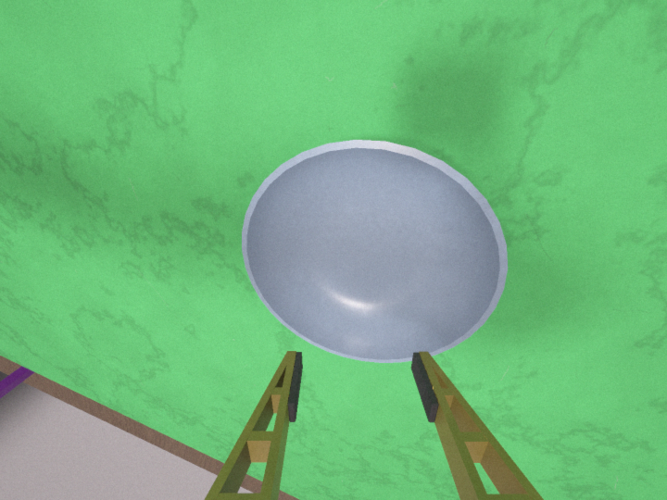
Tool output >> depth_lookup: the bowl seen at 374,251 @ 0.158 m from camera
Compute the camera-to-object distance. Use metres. 0.158
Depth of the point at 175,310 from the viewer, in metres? 0.244
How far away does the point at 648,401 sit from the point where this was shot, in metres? 0.17
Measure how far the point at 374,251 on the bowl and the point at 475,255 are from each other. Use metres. 0.053
